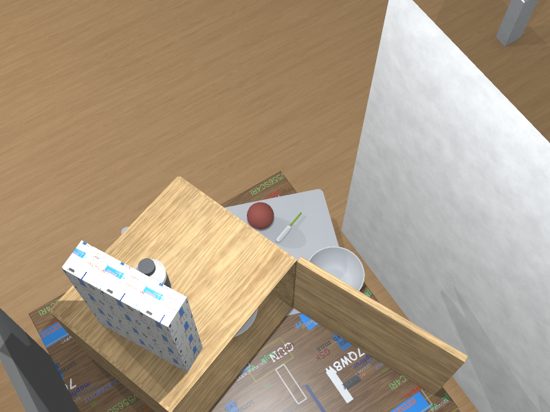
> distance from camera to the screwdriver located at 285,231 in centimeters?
176.7
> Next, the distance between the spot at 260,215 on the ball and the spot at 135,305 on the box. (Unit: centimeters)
67.4
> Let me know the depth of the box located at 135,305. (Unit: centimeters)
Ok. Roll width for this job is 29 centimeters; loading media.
109.2
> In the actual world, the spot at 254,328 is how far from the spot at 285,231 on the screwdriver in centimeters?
25.5
